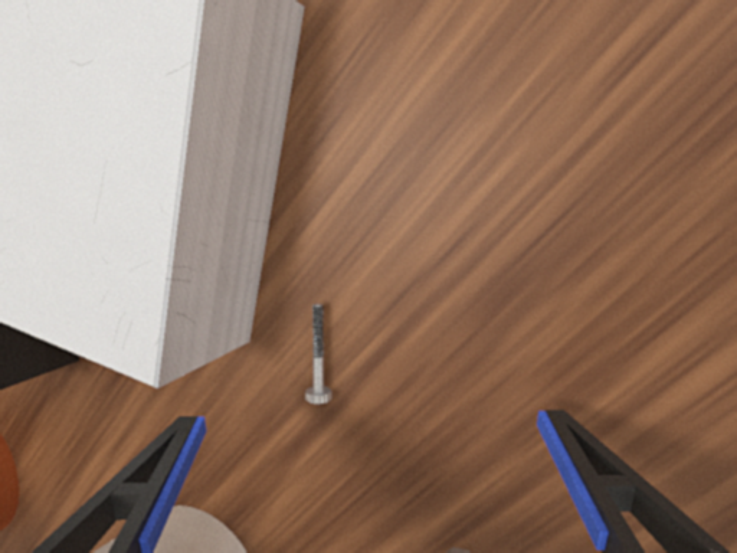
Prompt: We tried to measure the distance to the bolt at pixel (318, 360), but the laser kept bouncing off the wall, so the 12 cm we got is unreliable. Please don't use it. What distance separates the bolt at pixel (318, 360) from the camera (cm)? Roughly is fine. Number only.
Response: 14

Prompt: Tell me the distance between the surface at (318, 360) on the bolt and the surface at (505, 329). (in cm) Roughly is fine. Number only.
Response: 5

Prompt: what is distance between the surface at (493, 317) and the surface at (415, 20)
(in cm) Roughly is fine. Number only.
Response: 7

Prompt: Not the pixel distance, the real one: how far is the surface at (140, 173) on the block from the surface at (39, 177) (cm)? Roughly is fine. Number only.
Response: 3

